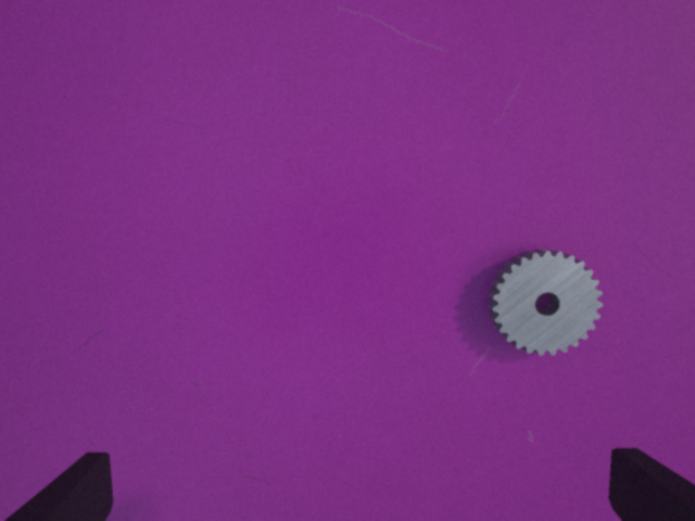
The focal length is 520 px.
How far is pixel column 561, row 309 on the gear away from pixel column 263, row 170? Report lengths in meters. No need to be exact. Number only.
0.12
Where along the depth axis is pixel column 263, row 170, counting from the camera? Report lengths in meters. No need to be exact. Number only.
0.19
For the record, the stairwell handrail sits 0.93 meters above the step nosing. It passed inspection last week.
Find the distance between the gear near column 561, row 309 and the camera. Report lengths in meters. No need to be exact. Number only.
0.19
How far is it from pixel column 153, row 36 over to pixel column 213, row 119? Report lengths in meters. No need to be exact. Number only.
0.04
